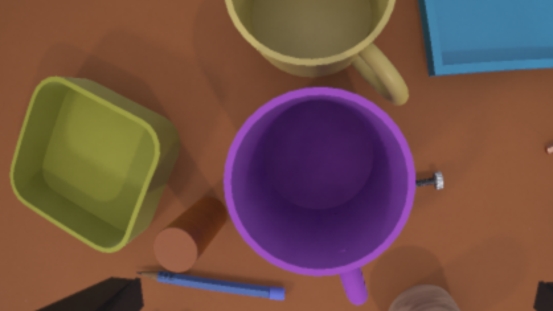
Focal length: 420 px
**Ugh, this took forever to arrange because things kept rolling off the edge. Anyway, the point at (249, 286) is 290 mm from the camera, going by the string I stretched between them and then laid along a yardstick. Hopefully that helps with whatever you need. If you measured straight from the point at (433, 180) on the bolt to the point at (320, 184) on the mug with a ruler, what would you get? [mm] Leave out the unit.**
76

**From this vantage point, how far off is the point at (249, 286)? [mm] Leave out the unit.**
290

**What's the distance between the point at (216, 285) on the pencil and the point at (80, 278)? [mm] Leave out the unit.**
119

